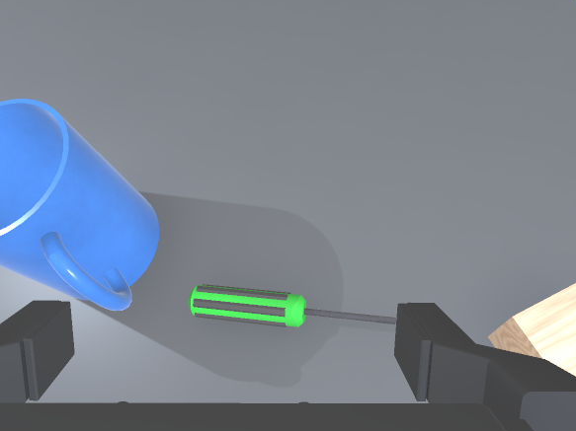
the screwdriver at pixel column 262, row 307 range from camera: 0.28 m.
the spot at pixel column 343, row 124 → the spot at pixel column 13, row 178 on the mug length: 0.23 m.
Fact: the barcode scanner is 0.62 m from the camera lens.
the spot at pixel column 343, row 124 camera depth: 0.34 m.
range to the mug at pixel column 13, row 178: 0.3 m.
